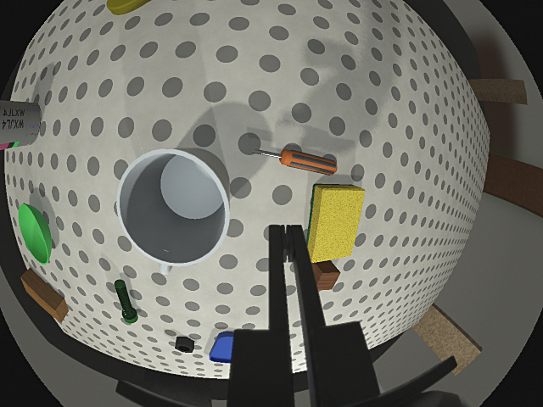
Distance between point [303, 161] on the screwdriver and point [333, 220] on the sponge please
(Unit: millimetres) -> Somewhere around 83 mm.
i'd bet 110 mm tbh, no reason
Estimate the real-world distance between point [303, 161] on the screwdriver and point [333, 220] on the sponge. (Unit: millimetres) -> It's about 83 mm.
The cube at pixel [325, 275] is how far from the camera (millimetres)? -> The depth is 235 mm.
